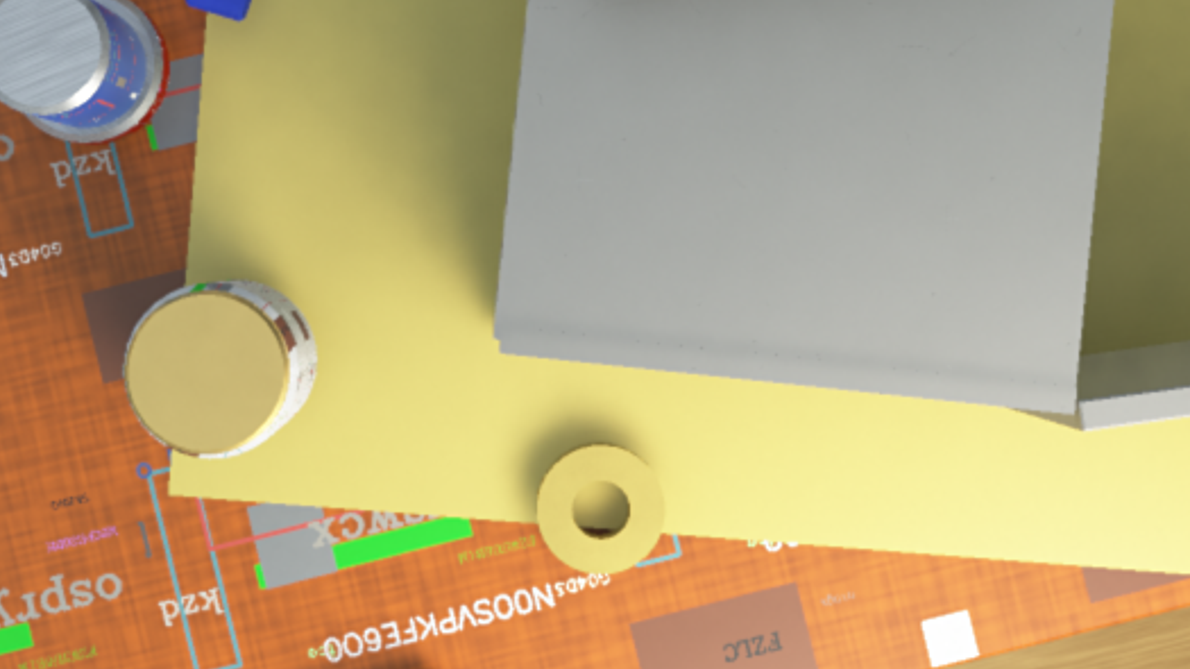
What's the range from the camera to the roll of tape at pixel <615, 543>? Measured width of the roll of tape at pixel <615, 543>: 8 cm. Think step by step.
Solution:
Real size = 8.0 cm (from the question)
Opposite edges: (538, 507), (663, 507)
Apparent size = 663 - 538 = 125 px
Focal length: about 2230 px
Distance from the camera = focal length * real size / apparent size = 2230 * 8.0 / 125 = 142.7 cm
